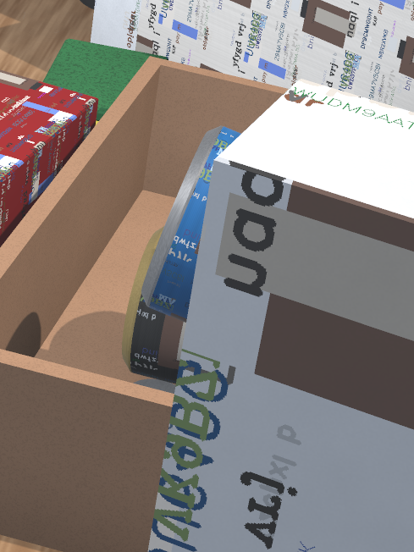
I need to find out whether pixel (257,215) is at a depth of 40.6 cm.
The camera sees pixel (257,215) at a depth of 36.9 cm.
